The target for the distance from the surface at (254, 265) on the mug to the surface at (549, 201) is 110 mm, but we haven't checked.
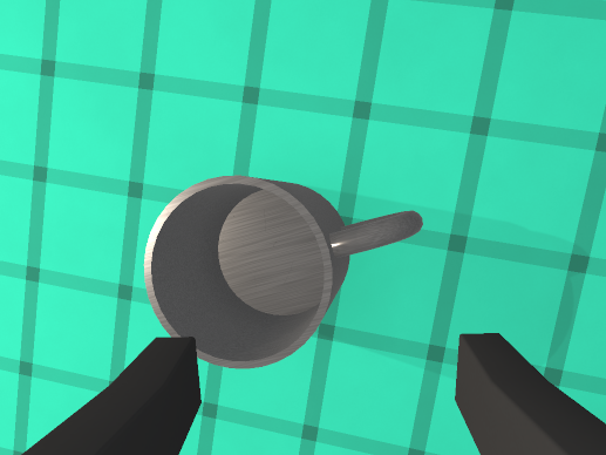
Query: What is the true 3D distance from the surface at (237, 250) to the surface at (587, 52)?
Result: 196 mm
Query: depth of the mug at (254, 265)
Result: 249 mm
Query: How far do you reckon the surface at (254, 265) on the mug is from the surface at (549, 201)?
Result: 152 mm
